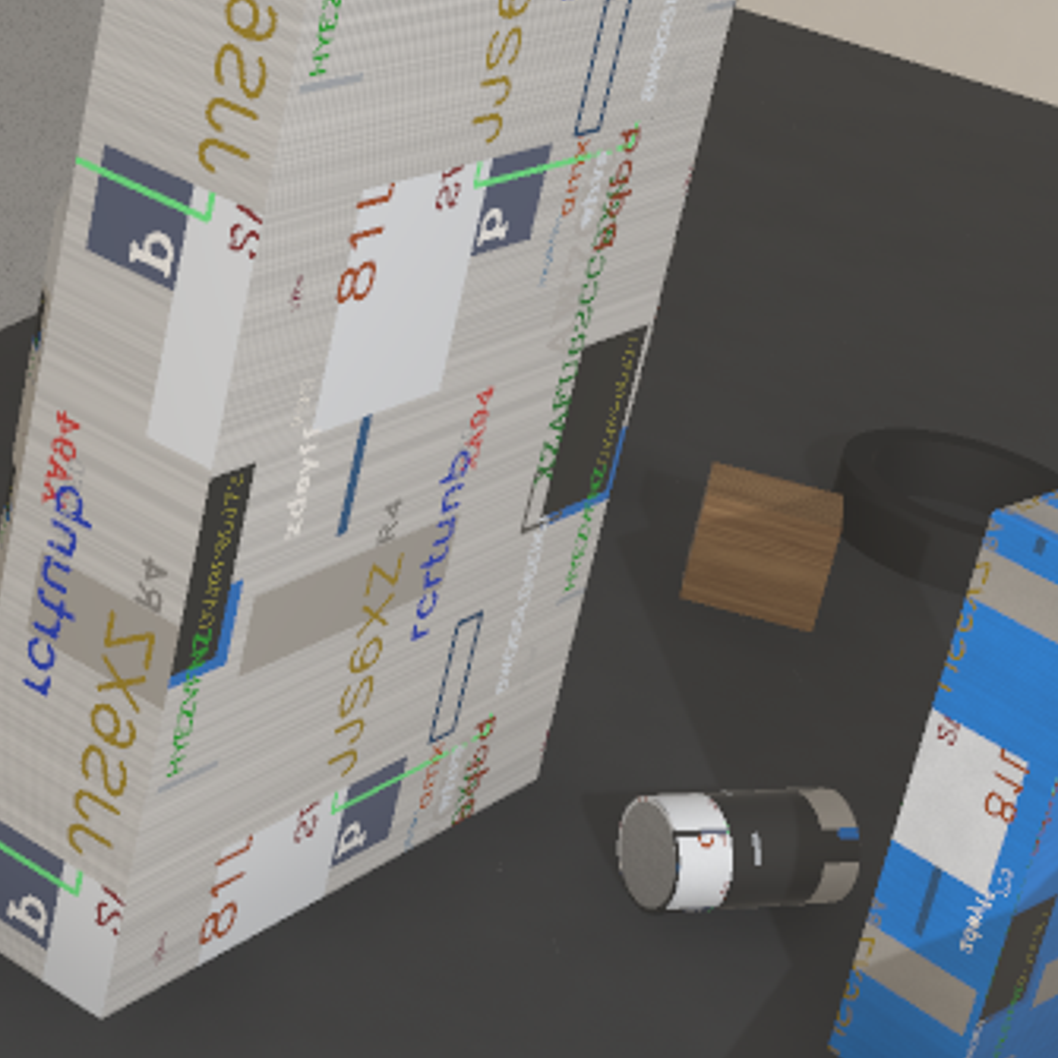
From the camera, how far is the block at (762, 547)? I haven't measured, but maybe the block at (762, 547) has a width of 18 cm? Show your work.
True span ~ 4.7 cm
Endpoints: (695, 528), (829, 564)
Apparent span = sqrt((829 - 695)**2 + (564 - 528)**2) = 139 px
Focal length ~ 2980 px
Depth = focal length * true span / apparent span = 2980 * 4.7 / 139 = 100.8 cm
